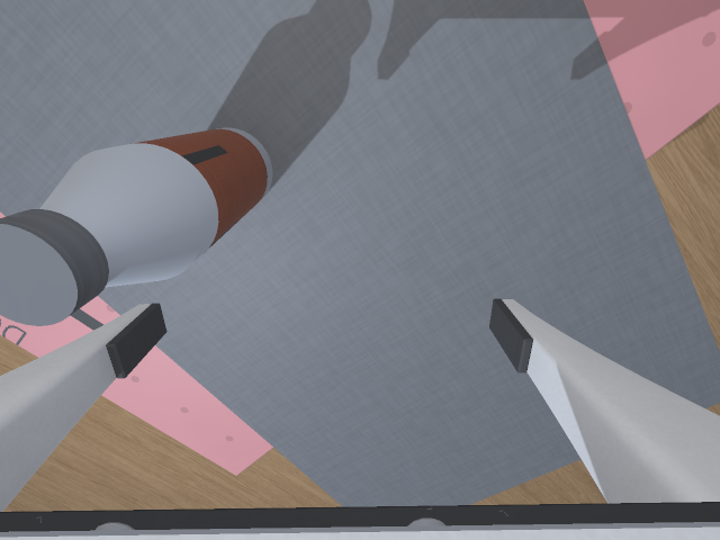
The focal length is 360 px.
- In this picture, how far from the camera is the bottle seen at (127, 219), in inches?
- About 4.6 in
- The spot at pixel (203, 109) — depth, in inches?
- About 9.2 in
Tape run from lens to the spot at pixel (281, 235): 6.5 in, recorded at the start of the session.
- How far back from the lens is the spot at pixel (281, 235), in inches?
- 6.5 in
